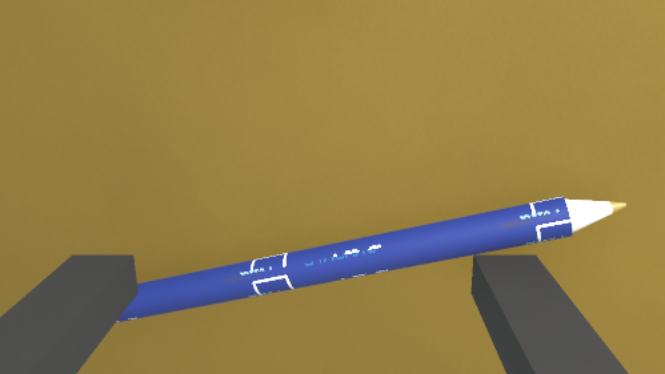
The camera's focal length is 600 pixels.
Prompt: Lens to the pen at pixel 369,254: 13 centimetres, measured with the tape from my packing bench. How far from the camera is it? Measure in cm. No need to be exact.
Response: 13 centimetres

